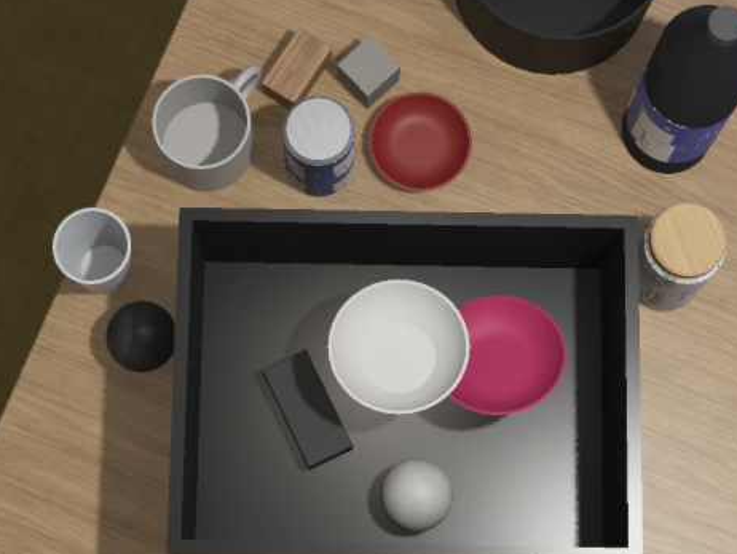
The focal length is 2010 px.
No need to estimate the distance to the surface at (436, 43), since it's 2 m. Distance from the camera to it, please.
2 m
